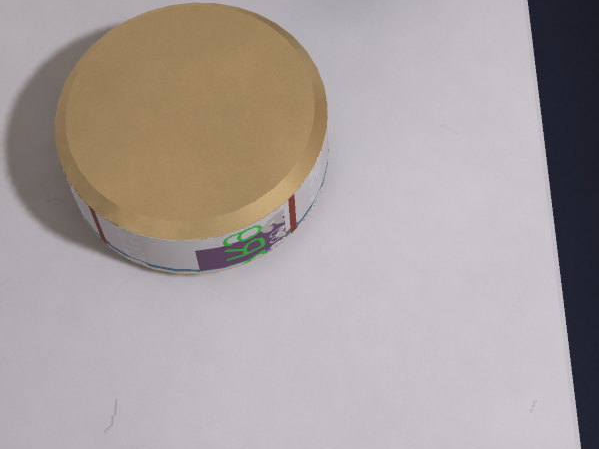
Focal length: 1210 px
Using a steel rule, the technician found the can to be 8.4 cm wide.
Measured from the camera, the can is 37.3 cm away.
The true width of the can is 8.4 cm.
